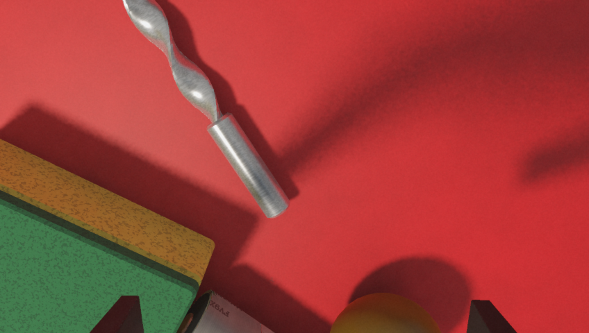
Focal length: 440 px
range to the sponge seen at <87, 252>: 13.1 centimetres
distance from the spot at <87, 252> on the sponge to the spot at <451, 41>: 13.4 centimetres
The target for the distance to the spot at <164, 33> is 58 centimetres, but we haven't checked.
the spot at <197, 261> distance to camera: 14.8 centimetres
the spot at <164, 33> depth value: 13.8 centimetres
